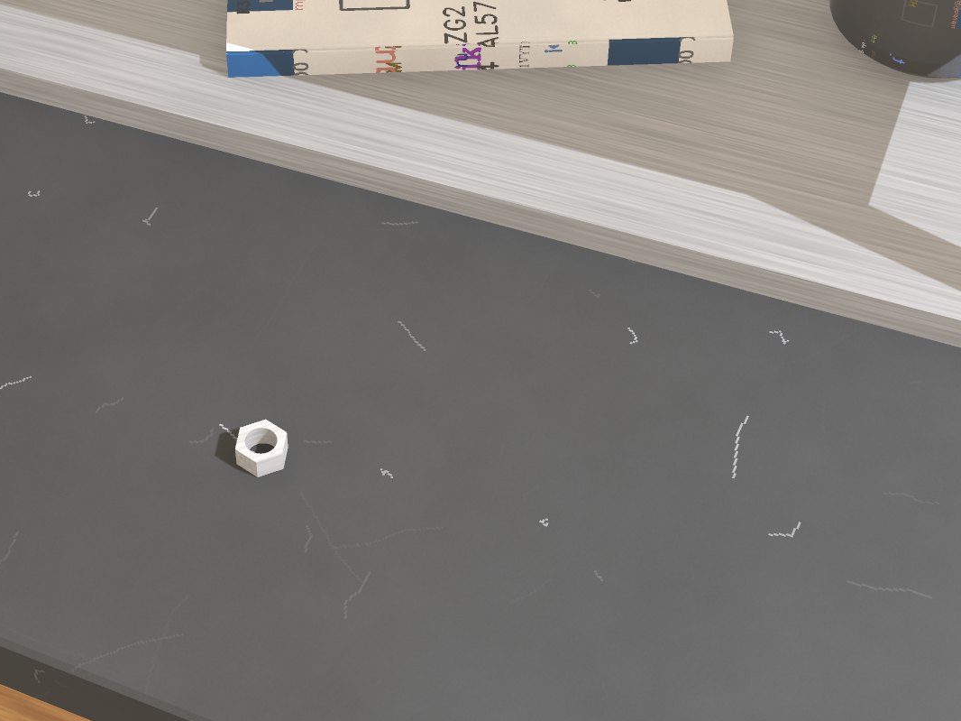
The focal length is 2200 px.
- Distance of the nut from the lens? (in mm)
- Approximately 745 mm
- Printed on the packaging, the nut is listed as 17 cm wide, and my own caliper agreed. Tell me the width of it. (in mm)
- Roughly 17 mm. The 17 cm figure must have the wrong number or unit.
